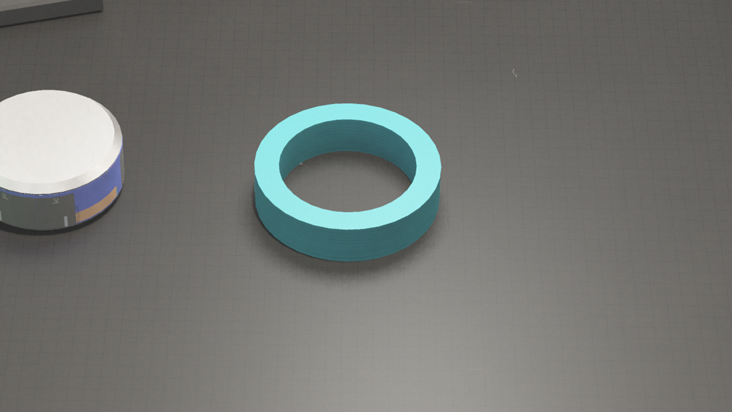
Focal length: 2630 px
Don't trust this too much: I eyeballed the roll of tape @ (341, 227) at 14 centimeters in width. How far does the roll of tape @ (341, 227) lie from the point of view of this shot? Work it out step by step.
Actual size ≈ 10.1 cm
Edges: (254, 182), (440, 182)
Apparent size = 440 - 254 = 186 px
Depth = focal length · actual size / apparent size = 2630 · 10.1 / 186 = 142.8 cm
